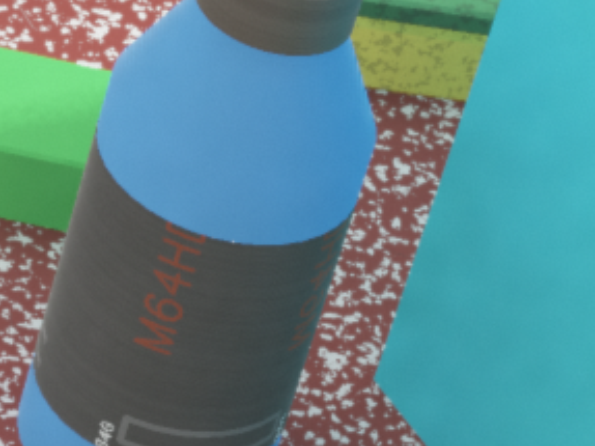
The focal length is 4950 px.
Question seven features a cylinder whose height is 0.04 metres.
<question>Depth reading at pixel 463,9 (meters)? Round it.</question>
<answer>1.06 metres</answer>
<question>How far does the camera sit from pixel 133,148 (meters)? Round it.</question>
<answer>0.9 metres</answer>
